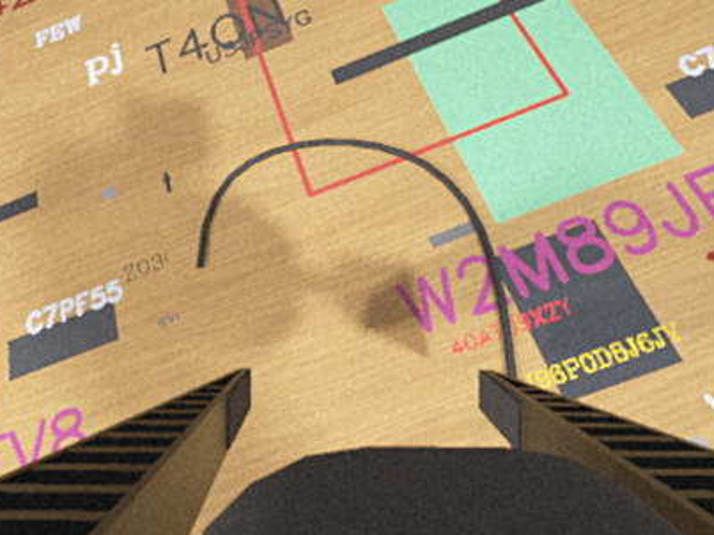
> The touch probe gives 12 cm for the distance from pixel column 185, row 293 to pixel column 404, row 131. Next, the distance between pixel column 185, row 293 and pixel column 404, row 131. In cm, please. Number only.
12
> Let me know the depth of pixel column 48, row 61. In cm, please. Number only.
24.3
